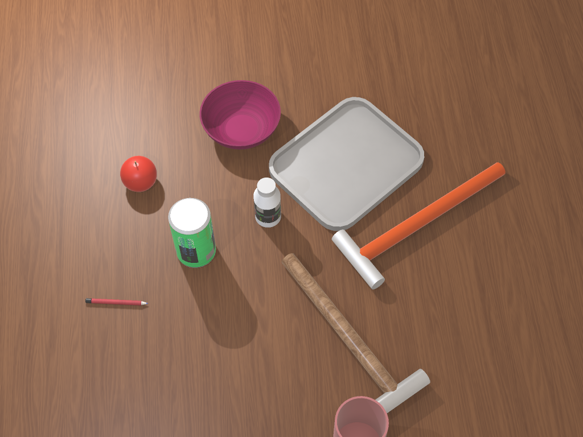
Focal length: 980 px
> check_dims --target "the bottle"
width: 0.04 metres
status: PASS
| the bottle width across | 0.04 metres |
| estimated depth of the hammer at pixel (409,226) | 1.52 metres |
